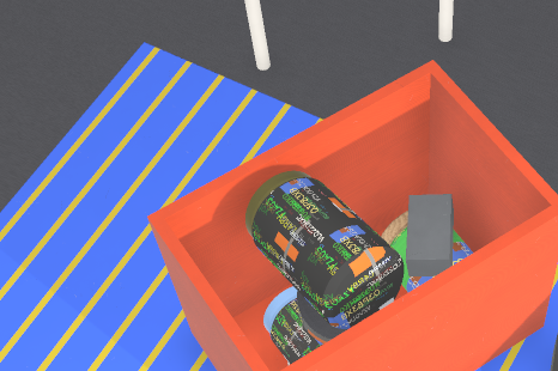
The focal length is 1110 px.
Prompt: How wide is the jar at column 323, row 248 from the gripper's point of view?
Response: Around 3.1 inches.

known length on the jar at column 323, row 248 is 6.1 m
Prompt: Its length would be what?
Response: That 6.1 m doesn't fit this picture. I'd estimate 6.1 inches.

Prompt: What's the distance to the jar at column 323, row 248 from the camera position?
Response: Around 36.2 inches.

